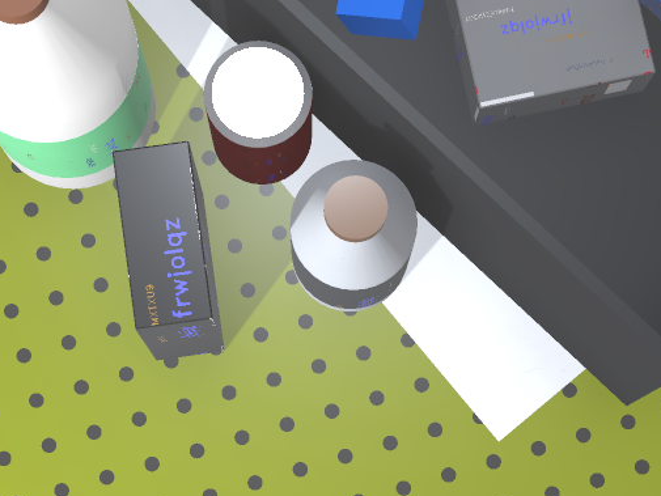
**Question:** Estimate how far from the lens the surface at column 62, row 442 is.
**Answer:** Around 1.46 m.

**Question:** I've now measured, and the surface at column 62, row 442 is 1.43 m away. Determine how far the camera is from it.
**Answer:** From what you told me, 1.43 m.

